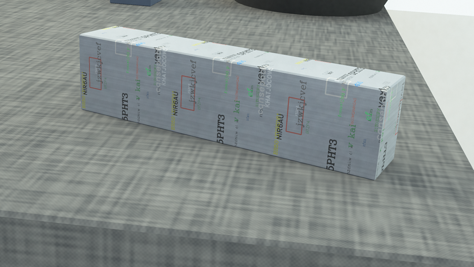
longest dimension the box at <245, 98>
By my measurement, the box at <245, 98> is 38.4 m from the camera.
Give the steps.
38.4 m can't be right, so I'll go by the picture.
Depth ≈ 38.4 cm
Opposite edges: (80, 74), (397, 129)
Size in pixels = √((397 − 80)² + (129 − 74)²) = 322 px
Focal length ≈ 670 px
Physical size = depth × size in pixels / focal length = 38.4 × 322 / 670 = 18.5 cm
